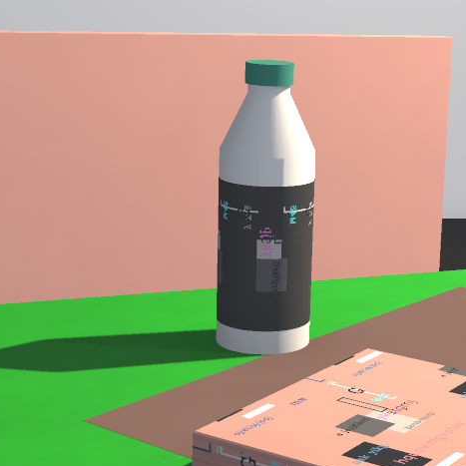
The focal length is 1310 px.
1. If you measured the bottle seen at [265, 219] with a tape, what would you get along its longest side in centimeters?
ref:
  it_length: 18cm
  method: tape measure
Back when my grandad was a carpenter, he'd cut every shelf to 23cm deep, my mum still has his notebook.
18cm
